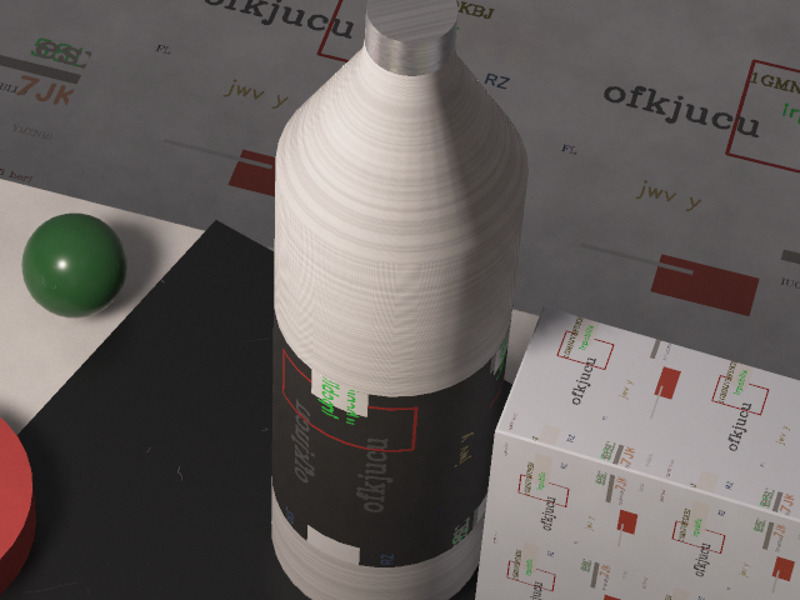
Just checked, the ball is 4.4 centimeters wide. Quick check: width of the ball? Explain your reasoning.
True size = 4.4 cm (from the question)
No estimate is needed, so the answer is 4.4 cm.
